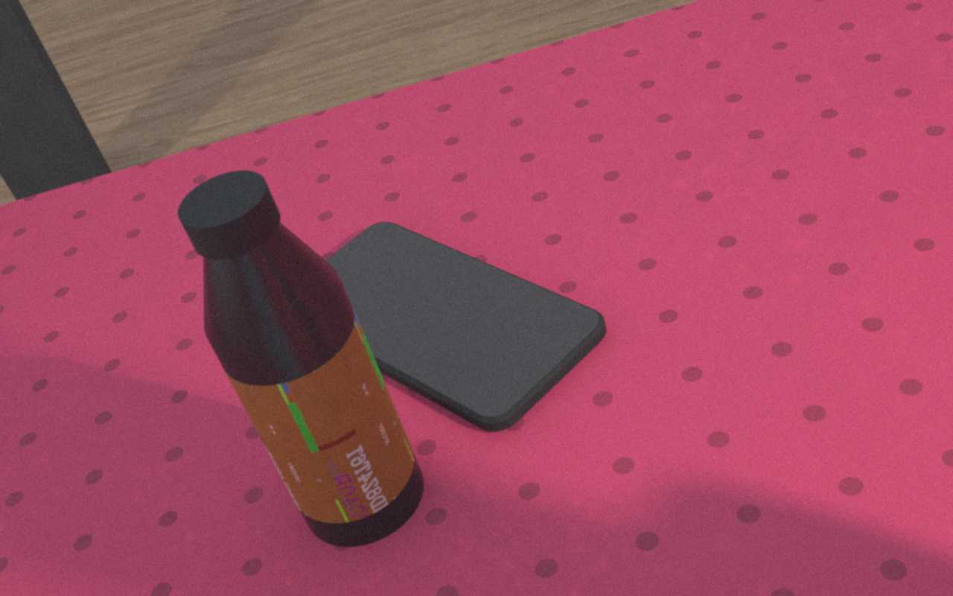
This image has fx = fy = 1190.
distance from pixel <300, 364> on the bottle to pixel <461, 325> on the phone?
140 millimetres
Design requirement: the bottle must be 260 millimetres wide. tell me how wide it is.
48 millimetres
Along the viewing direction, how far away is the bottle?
397 millimetres
